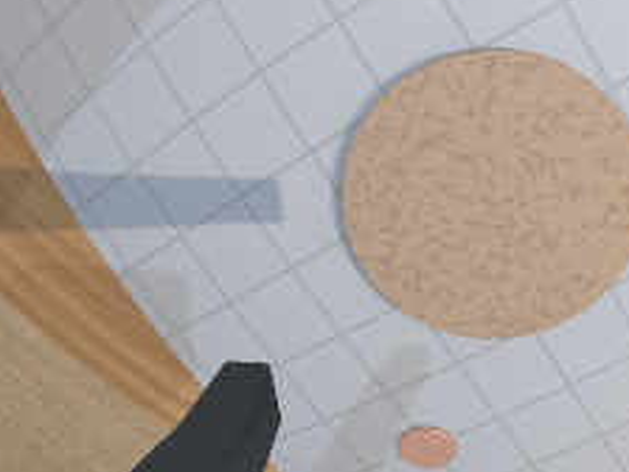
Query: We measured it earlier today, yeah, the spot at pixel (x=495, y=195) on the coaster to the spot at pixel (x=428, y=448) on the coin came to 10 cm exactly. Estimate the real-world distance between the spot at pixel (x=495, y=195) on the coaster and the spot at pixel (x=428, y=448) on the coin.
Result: You said it's 10 cm.
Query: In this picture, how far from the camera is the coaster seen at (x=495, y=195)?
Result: Depth: 16.2 cm.
